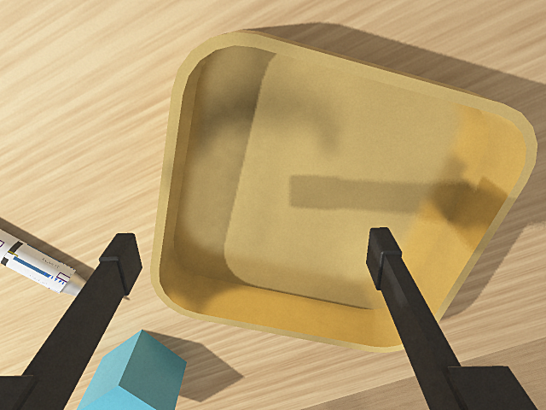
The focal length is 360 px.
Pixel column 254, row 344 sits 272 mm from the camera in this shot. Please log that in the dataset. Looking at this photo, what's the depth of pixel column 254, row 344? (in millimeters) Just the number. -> 272
